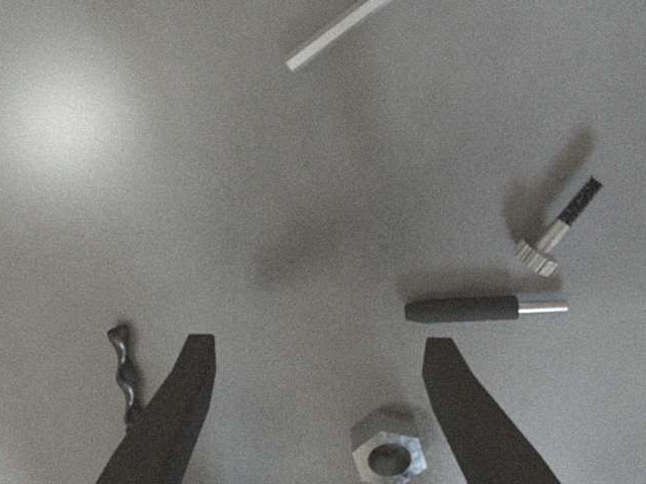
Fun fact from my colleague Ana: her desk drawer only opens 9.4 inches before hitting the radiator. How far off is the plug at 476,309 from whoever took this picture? 8.8 inches
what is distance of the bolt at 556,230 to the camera 8.2 inches
